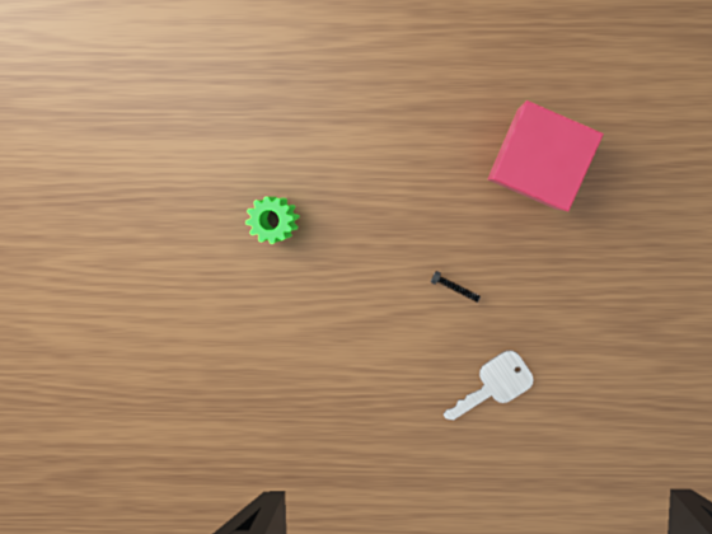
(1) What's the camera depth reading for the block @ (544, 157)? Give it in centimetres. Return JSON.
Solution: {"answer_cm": 32.6}
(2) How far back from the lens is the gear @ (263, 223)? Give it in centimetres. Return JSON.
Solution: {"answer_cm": 38.2}
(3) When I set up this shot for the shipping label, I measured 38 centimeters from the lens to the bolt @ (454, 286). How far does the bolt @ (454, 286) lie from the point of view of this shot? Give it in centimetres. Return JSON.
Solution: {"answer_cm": 38}
